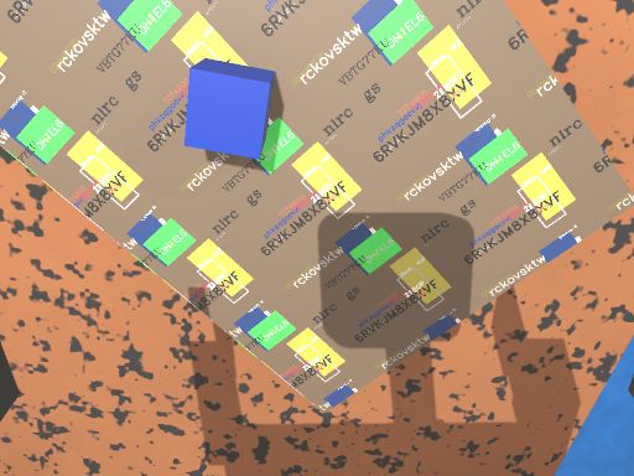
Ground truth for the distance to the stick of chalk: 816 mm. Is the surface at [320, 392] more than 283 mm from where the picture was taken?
No.

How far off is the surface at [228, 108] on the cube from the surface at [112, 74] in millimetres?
48 mm.

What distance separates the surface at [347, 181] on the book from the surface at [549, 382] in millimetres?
168 mm.

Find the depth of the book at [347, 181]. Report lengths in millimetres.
186 mm.

